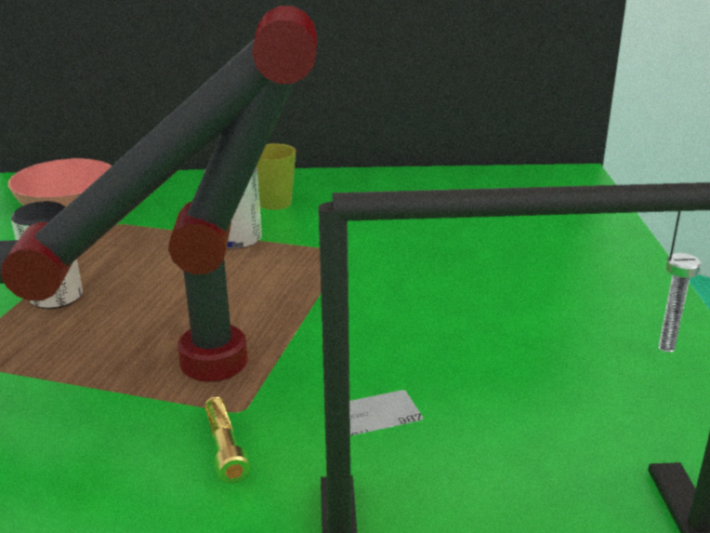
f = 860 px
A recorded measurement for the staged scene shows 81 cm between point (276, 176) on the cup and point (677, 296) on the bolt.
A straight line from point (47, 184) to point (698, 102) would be 224.2 cm long.
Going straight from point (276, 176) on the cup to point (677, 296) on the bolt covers 81 cm.
